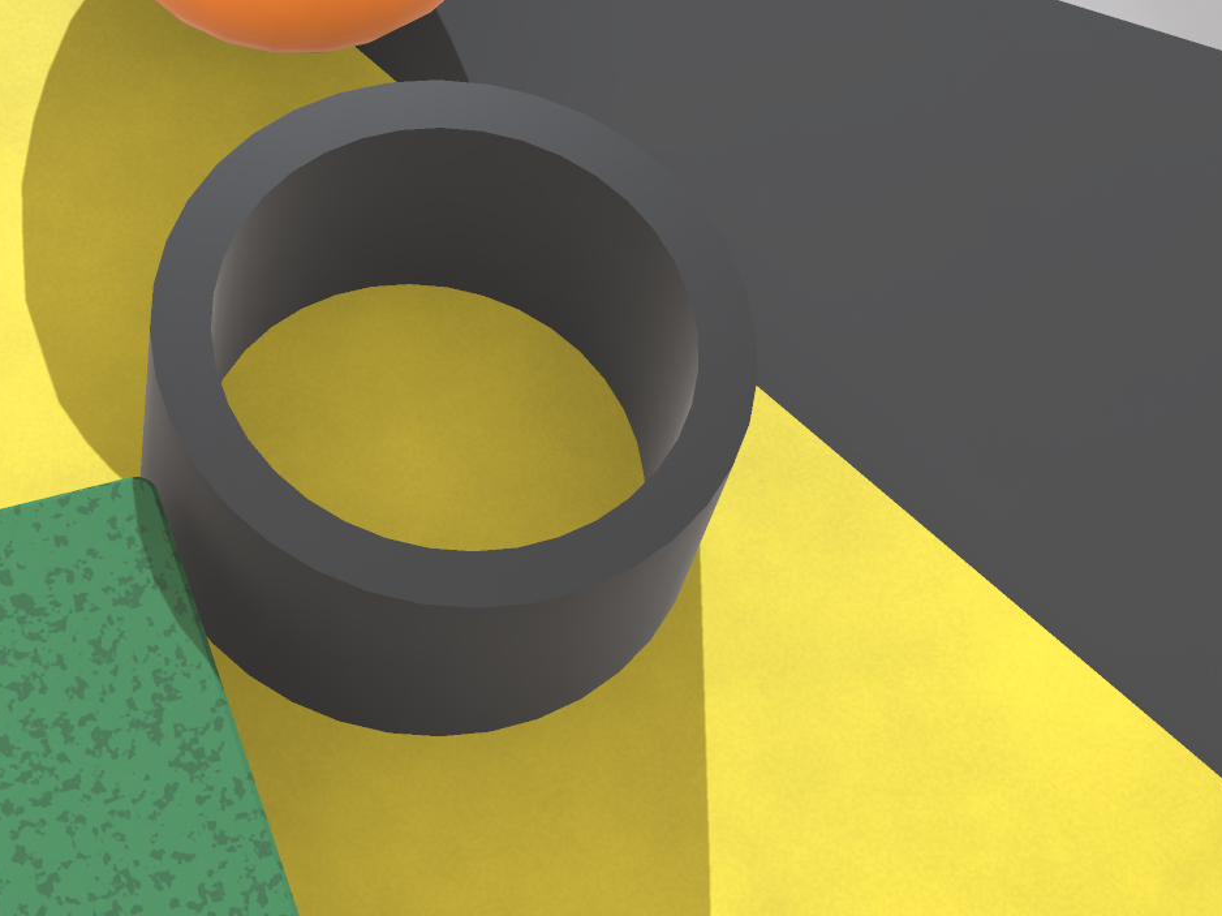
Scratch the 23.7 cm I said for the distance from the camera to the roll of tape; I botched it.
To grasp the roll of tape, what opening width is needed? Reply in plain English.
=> 9.2 cm or so.
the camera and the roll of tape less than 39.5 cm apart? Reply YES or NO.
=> NO.
